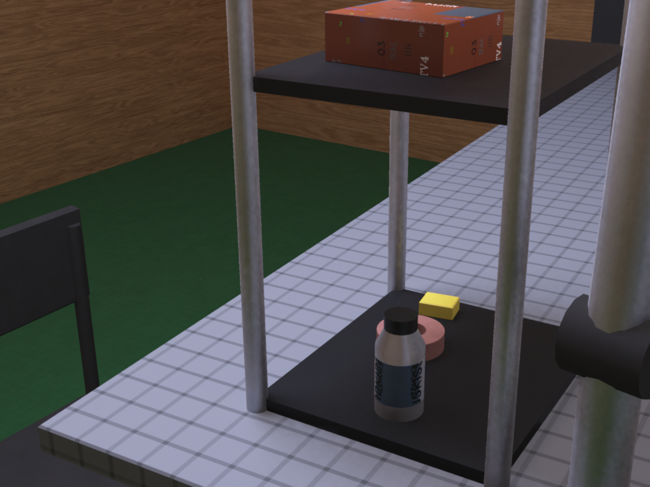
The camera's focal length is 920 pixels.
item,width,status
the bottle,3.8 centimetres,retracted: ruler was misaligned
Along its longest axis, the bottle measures 10.4 centimetres.
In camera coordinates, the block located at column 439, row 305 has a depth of 100.3 centimetres.
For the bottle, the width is 4.4 centimetres.
